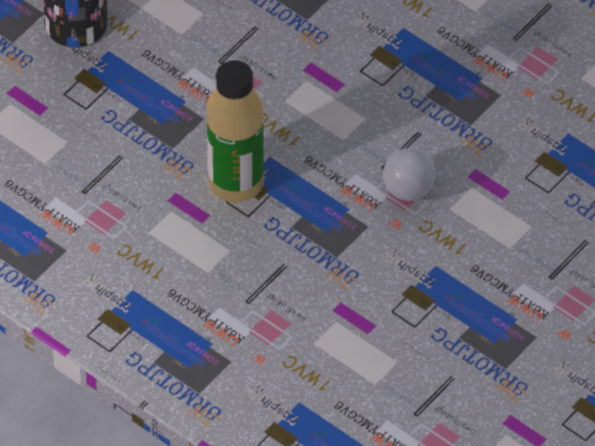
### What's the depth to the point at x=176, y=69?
I'd say 5.33 m.

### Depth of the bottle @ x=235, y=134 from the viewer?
It's roughly 5.17 m from the lens.

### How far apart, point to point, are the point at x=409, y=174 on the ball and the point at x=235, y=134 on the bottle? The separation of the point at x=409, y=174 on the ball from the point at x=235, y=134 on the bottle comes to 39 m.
That 39 m doesn't fit this picture. I'd estimate 0.15 m.

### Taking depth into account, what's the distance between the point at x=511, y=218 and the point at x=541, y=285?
Somewhere around 0.07 m.

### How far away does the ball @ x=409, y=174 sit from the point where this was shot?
Close to 5.22 m.

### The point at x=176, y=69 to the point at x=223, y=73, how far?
I'd say 0.19 m.

